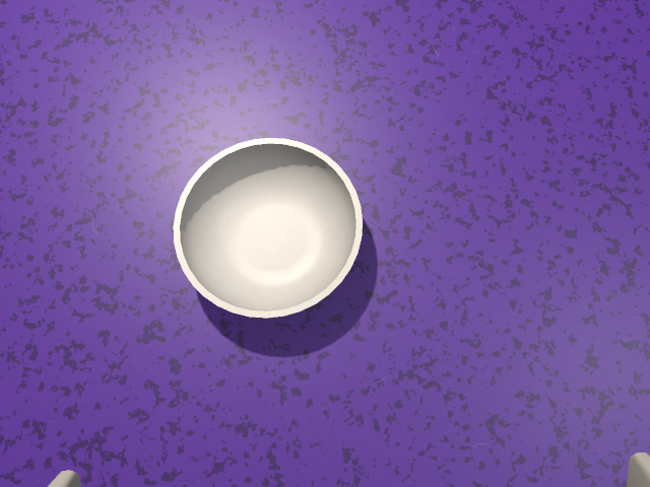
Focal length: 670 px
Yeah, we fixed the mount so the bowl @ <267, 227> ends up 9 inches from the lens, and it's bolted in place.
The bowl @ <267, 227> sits 9 inches from the camera.
